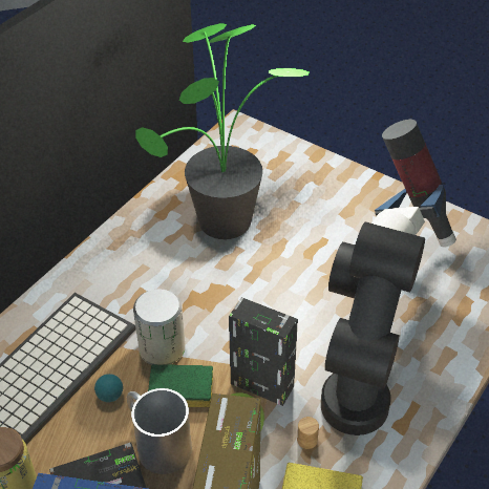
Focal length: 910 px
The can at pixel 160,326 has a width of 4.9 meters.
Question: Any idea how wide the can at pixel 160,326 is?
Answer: 4.9 meters can't be right. It looks like about 0.07 meters.

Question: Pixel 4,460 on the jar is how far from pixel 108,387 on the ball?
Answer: approx. 0.235 meters

